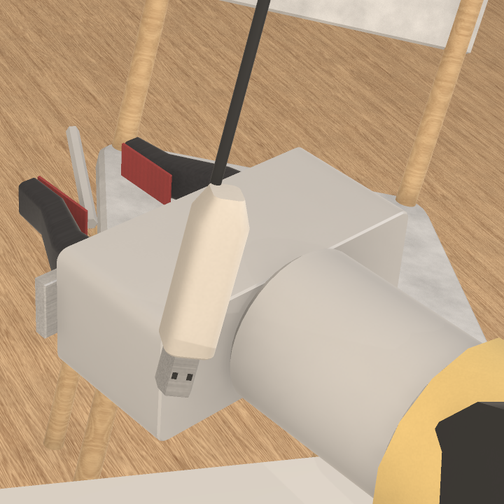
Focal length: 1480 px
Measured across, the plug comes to 1.4 cm.
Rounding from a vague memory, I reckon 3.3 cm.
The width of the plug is 1.4 cm.
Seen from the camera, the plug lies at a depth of 32.4 cm.
